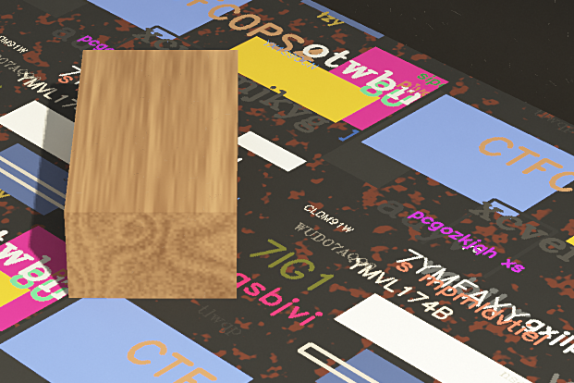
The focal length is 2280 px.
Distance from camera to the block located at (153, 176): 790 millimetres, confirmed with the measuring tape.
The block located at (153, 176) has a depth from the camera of 790 millimetres.
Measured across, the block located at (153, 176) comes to 58 millimetres.
